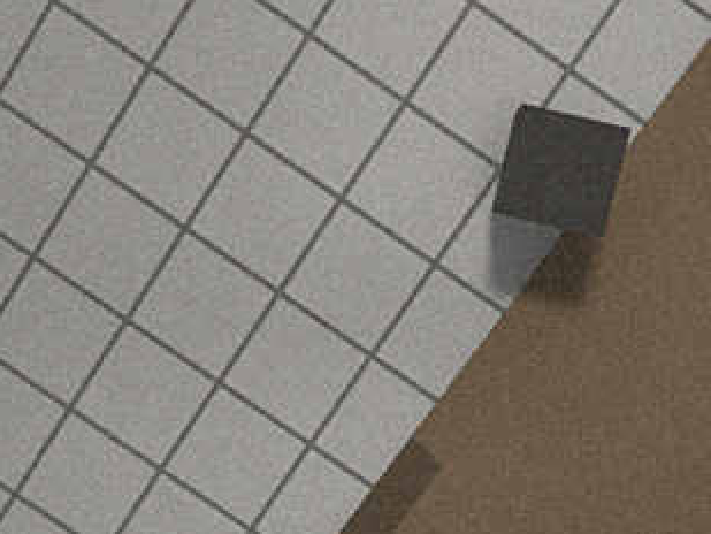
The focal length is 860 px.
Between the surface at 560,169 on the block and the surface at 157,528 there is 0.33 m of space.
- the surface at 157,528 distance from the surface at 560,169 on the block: 0.33 m
